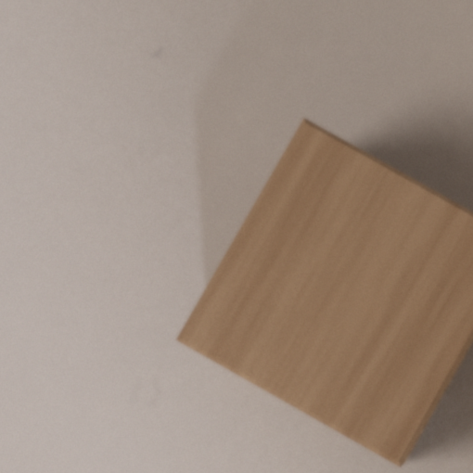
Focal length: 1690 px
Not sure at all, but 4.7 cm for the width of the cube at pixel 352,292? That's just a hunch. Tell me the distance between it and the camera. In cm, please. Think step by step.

True span ≈ 3.7 cm
Edge pixels: (240, 228), (465, 355)
Span in the image = √((465 - 240)² + (355 - 228)²) = 258 px
Depth = focal length × true span / span in the image = 1690 × 3.7 / 258 = 24.2 cm
